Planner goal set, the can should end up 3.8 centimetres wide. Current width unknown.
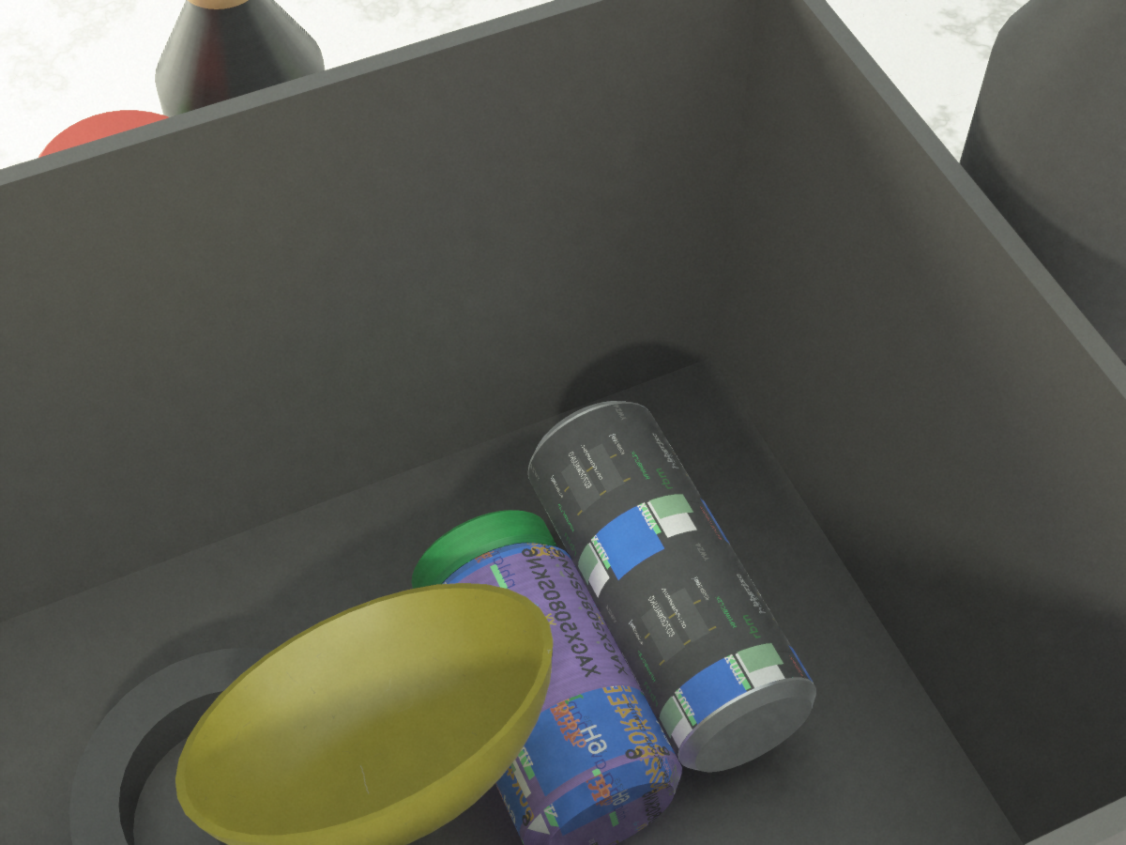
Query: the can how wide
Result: 5.1 centimetres
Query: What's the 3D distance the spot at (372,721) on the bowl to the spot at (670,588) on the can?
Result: 11.1 centimetres
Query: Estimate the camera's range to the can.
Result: 56.3 centimetres
